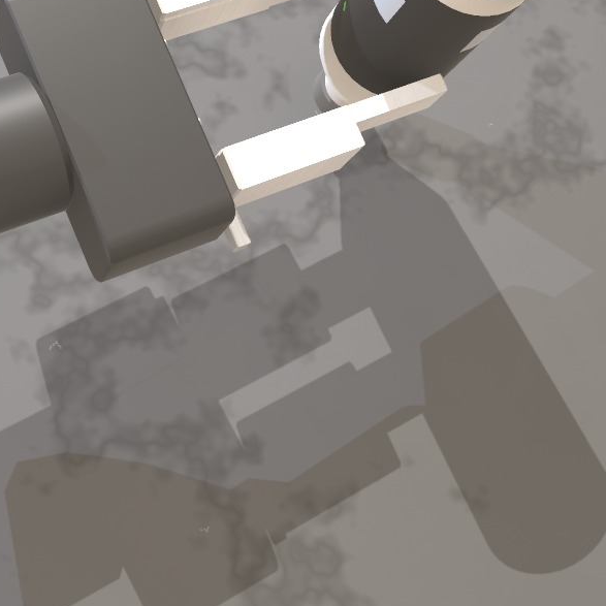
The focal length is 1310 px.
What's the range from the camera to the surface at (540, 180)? The surface at (540, 180) sits 0.657 m from the camera.
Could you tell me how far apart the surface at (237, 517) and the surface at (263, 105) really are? Straight-line distance, the surface at (237, 517) to the surface at (263, 105): 0.207 m.
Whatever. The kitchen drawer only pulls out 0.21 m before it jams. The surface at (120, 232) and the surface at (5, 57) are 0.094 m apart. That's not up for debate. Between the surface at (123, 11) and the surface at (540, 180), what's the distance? Measured point to point, the surface at (123, 11) and the surface at (540, 180) are 0.24 m apart.
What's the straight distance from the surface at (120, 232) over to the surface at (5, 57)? Measured point to point, the surface at (120, 232) and the surface at (5, 57) are 0.094 m apart.
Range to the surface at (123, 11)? The distance between the lens and the surface at (123, 11) is 0.478 m.
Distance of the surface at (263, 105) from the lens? The depth of the surface at (263, 105) is 0.625 m.
